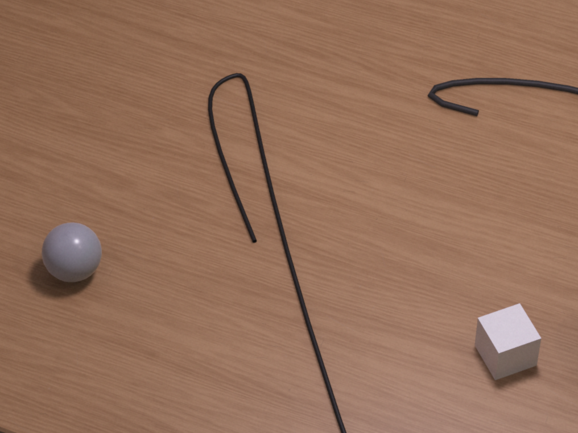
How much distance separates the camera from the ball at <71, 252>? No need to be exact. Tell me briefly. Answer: Roughly 1.3 metres from the viewpoint.
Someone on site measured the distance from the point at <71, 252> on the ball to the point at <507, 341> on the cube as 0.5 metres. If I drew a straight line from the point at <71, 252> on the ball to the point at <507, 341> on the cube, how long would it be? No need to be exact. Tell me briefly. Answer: 0.5 metres, as you mentioned.
